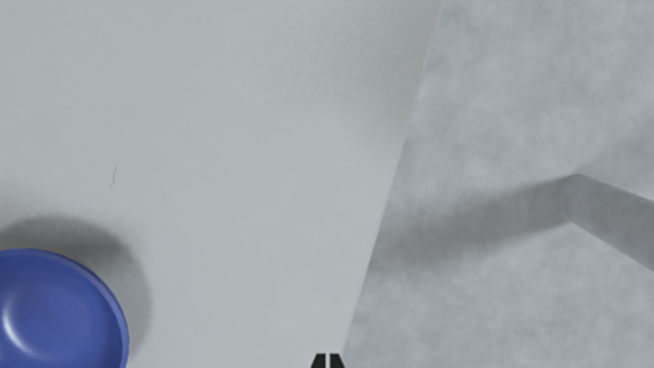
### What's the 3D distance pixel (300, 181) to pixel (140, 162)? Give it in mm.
Around 83 millimetres, point to point.

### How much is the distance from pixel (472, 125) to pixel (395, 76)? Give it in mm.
Straight line: 708 millimetres.

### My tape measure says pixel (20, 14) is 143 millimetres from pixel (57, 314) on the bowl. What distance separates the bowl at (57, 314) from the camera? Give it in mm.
It's 247 millimetres away.

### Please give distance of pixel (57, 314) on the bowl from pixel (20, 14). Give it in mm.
It comes to 143 millimetres.

